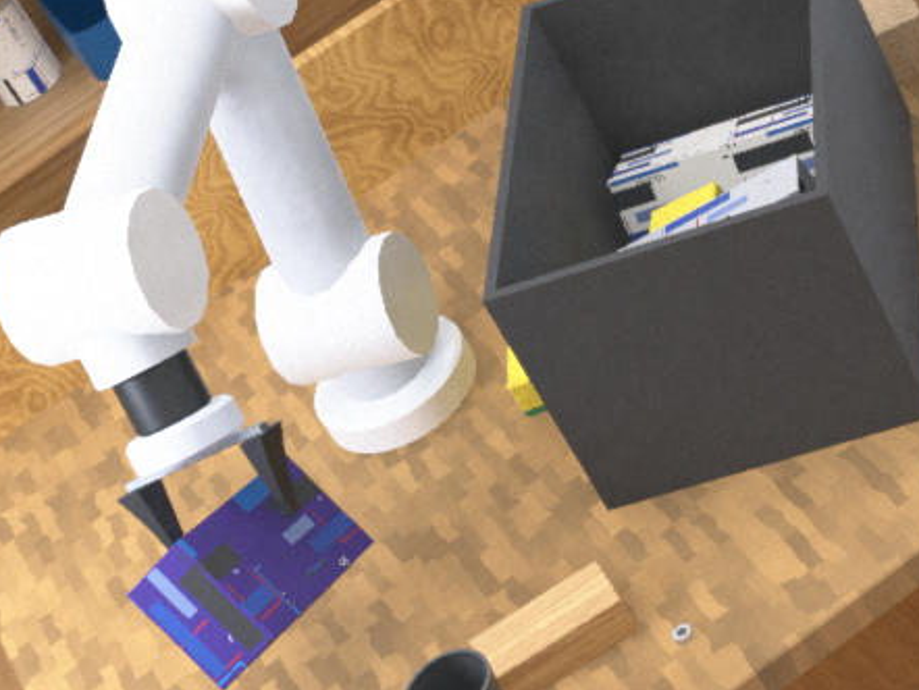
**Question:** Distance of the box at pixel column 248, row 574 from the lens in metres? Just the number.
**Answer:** 1.76

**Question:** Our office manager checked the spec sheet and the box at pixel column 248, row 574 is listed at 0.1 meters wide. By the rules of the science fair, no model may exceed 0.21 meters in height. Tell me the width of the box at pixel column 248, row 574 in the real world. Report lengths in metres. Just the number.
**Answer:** 0.1

